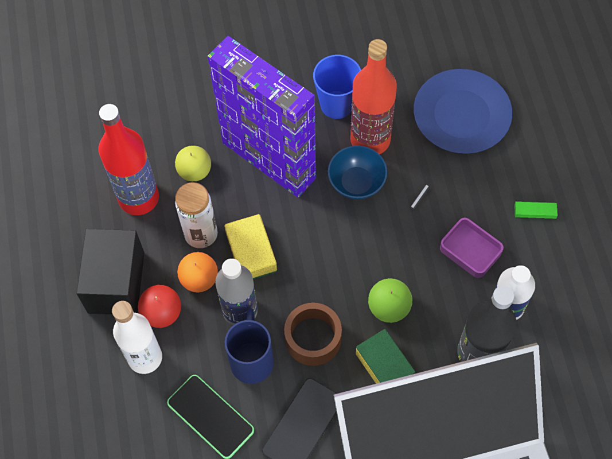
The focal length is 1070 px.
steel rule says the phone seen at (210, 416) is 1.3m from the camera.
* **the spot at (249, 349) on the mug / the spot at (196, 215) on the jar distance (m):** 0.18
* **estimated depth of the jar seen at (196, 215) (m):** 1.31
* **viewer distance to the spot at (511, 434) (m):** 1.26
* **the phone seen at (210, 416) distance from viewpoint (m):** 1.3
